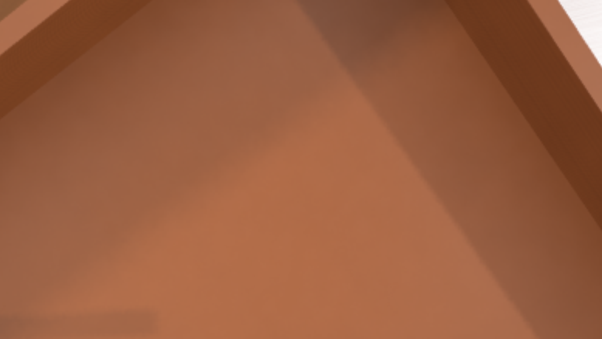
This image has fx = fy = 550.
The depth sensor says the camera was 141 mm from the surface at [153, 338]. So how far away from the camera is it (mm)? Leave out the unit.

141

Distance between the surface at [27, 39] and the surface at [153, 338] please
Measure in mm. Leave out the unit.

80

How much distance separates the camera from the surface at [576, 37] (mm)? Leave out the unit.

113

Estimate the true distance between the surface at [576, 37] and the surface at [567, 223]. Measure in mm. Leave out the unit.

56

